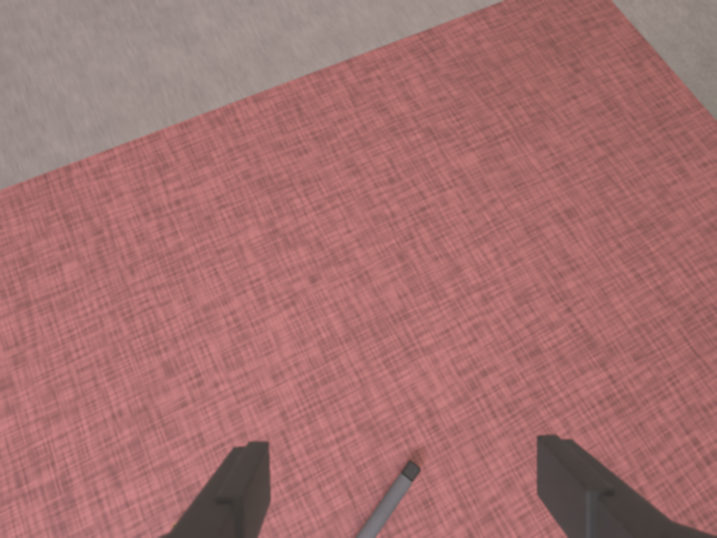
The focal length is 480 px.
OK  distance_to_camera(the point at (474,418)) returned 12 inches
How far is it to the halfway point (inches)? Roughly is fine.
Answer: 6 inches
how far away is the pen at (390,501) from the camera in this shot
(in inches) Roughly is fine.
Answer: 11 inches
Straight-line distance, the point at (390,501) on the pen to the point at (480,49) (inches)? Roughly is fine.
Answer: 14 inches
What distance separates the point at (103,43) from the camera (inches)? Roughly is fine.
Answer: 46 inches
